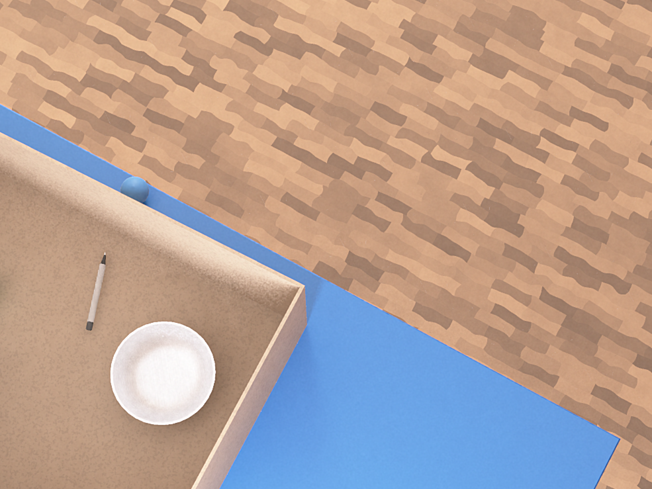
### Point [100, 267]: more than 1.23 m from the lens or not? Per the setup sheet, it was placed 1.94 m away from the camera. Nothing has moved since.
yes

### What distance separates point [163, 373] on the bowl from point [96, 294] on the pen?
around 0.13 m

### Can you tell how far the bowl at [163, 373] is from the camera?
around 1.91 m

